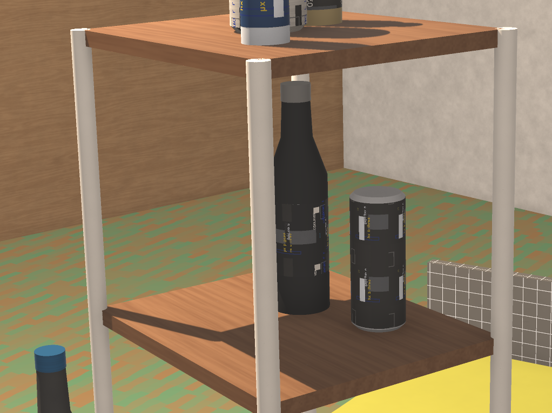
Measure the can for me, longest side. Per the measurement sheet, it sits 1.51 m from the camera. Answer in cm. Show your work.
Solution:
Distance = 151.0 cm (your figure)
Edges: (377, 186), (378, 331)
Size in the image = sqrt((378 - 377)^2 + (331 - 186)^2) = 145 px
Focal length: about 1280 px
Physical size = distance * size in the image / focal length = 151.0 * 145 / 1280 = 17.1 cm
